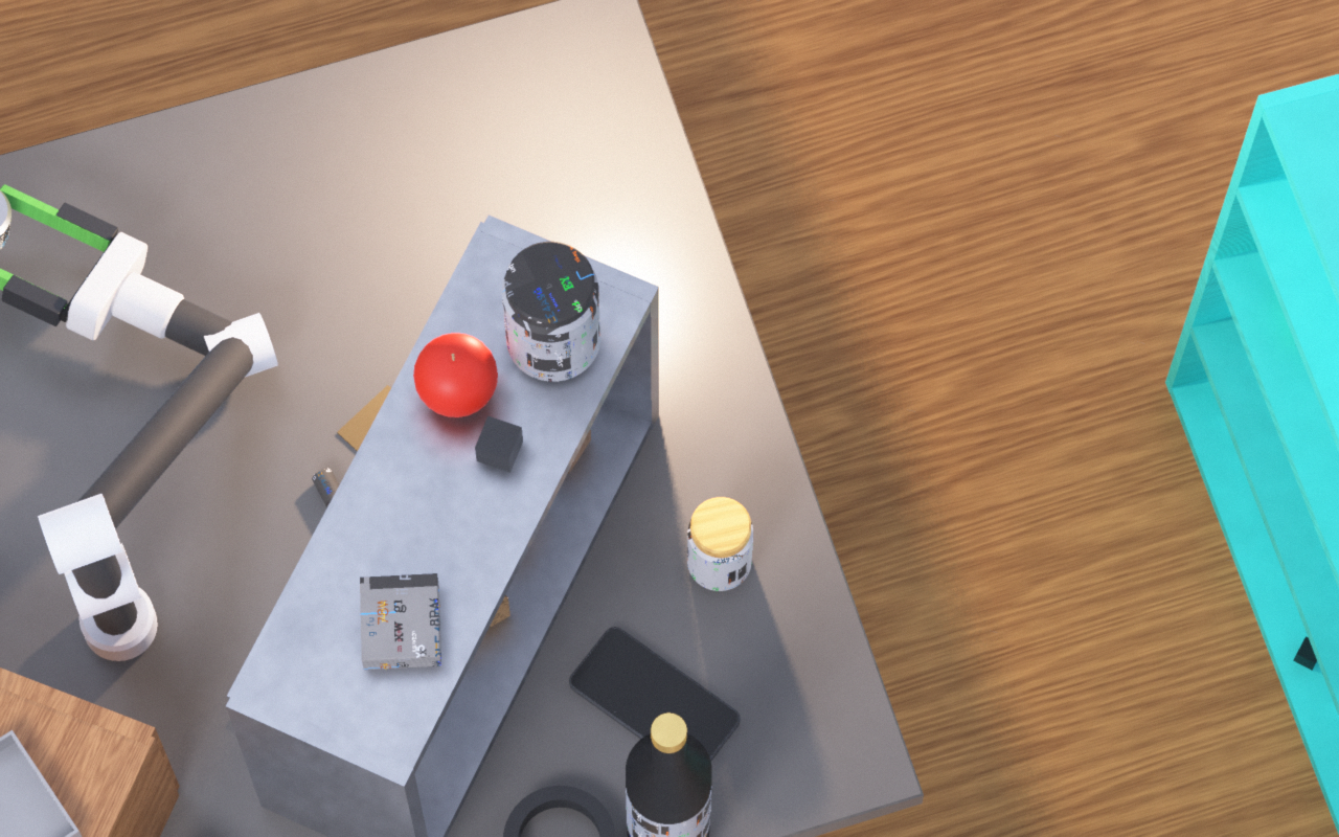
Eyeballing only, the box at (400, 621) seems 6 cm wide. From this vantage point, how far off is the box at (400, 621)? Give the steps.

True span ≈ 6.7 cm
Edges: (361, 623), (439, 620)
Span in the image = √((439 − 361)² + (623 − 620)²) = 78 px
Focal length ≈ 3590 px
Depth = focal length × true span ÷ span in the image = 3590 × 6.7 ÷ 78 = 308.4 cm
